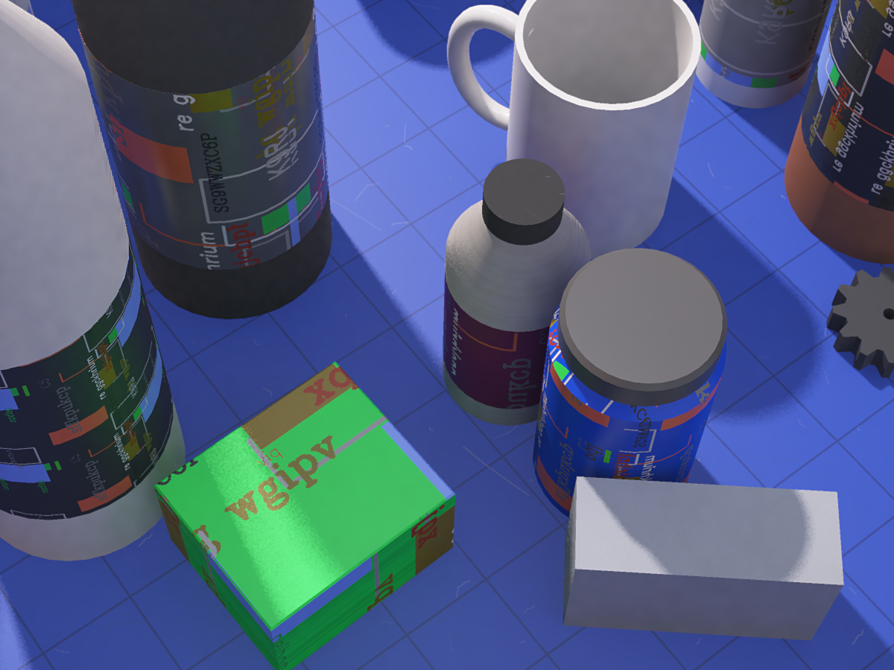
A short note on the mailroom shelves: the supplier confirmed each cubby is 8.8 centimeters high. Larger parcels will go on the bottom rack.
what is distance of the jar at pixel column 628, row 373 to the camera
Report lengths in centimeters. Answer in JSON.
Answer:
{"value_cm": 57}
